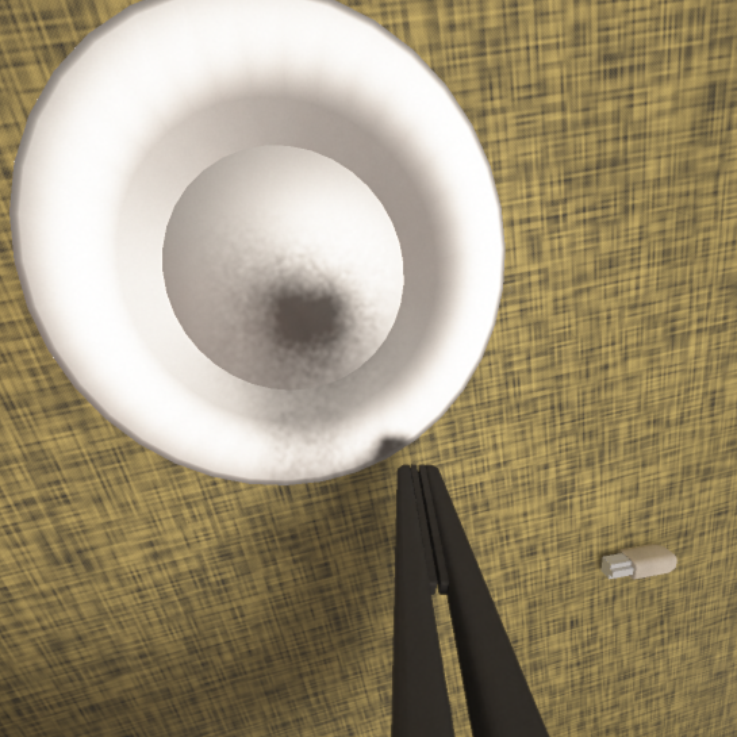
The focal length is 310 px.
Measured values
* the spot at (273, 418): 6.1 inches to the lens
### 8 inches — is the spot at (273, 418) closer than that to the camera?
Yes

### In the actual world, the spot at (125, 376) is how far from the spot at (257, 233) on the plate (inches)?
3.3 inches

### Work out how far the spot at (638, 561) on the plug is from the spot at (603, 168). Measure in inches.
9.5 inches

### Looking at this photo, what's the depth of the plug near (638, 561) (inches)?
8.1 inches

